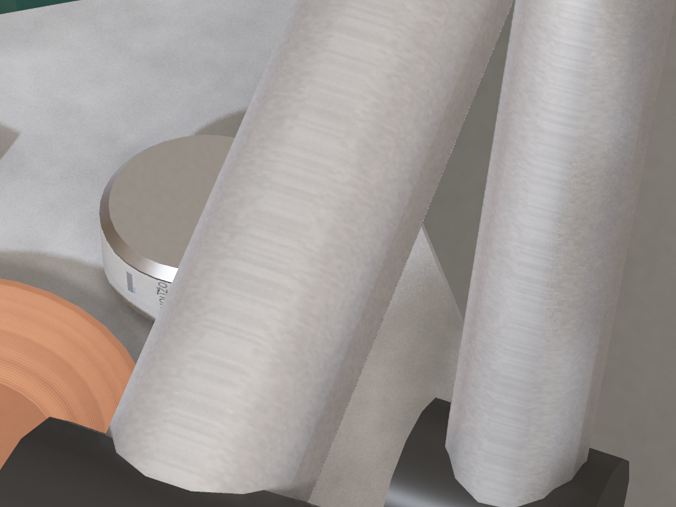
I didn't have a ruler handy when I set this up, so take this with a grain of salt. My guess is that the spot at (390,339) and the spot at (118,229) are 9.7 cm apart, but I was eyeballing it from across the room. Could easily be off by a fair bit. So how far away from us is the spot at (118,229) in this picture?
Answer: 114.6 cm.
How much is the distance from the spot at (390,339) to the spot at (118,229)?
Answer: 11.7 cm.
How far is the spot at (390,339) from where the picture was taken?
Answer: 115.3 cm.
